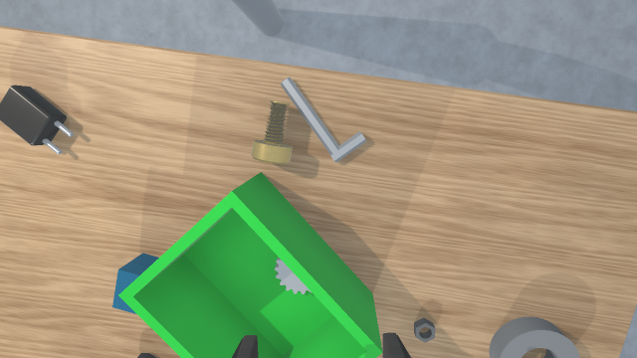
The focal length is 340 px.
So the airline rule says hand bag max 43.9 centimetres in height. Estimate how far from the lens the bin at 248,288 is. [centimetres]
30.4 centimetres.
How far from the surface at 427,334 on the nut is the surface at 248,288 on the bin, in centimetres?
16.1 centimetres.
